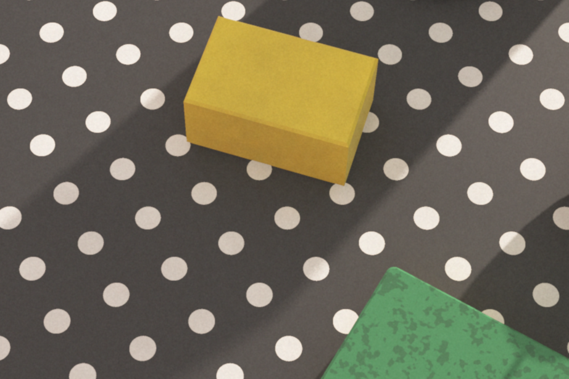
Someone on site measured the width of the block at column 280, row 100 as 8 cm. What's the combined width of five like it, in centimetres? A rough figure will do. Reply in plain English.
That comes to 40 cm.
